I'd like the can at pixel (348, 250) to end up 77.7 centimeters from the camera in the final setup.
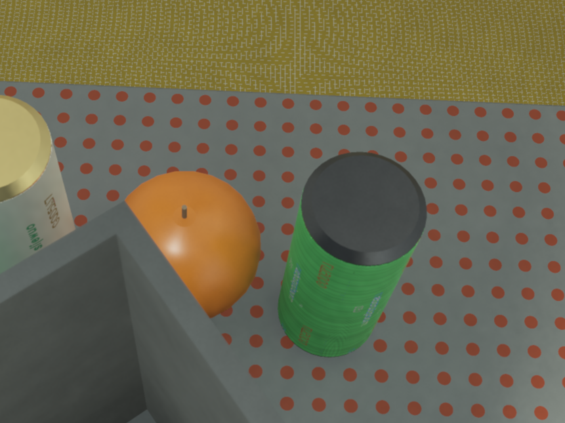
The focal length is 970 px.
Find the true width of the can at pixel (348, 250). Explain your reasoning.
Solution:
Distance ≈ 41.8 cm
Edges: (294, 228), (398, 280)
Size in the image = √((398 − 294)² + (280 − 228)²) = 116 px
Actual size = distance × size in the image ÷ focal length = 41.8 × 116 ÷ 970 = 5.0 cm
